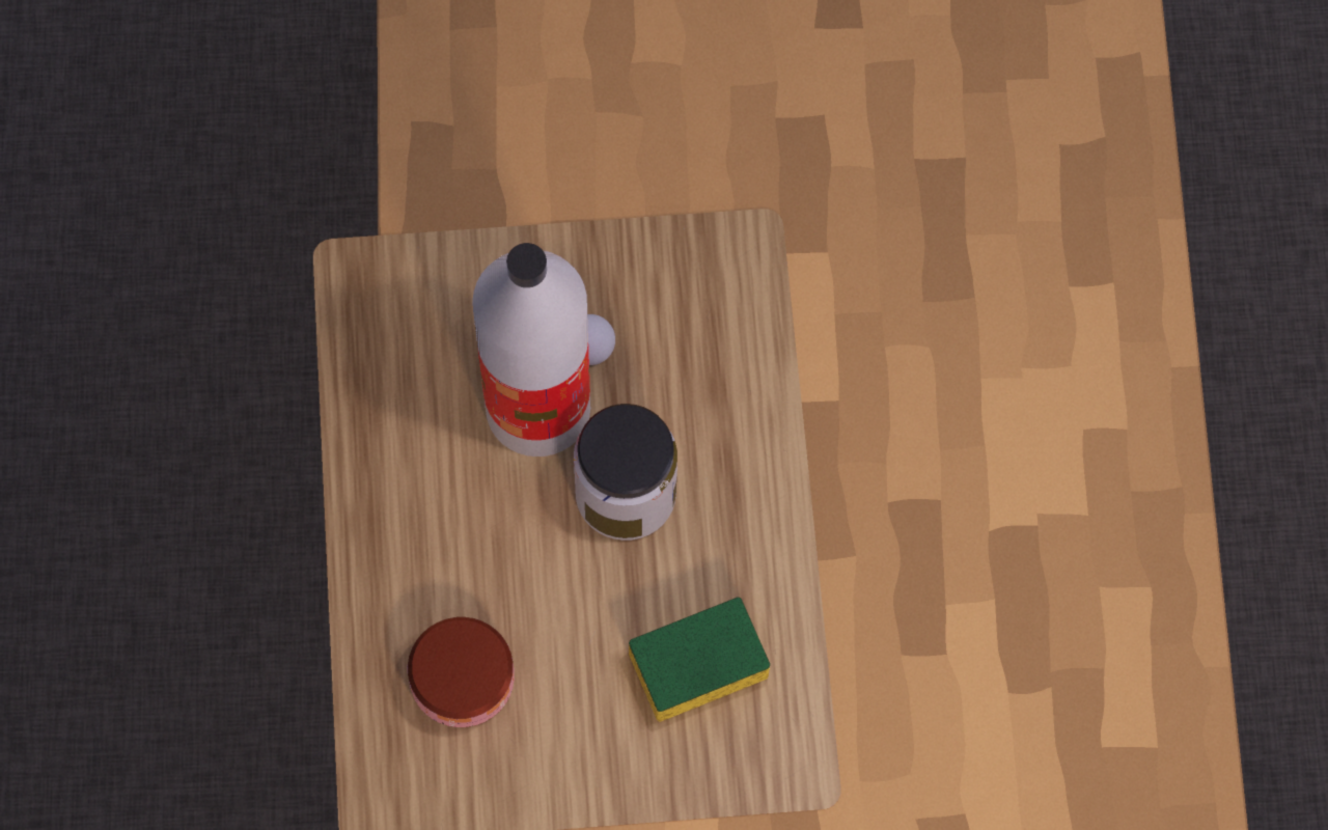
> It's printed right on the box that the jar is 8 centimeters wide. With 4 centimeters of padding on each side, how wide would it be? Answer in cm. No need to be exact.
16 centimeters
